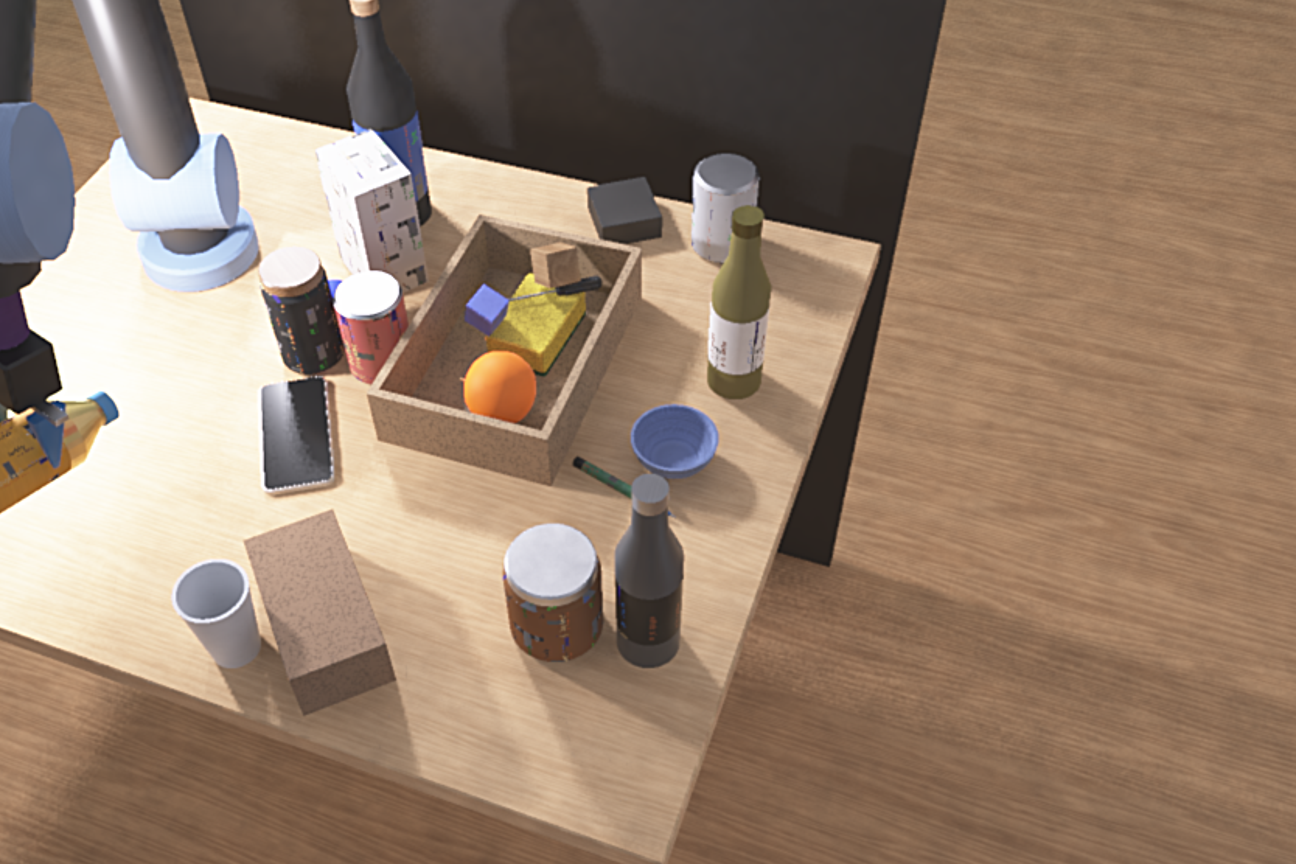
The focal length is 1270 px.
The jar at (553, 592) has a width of 8.5 cm.
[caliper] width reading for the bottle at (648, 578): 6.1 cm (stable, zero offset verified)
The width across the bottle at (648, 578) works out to 6.1 cm.
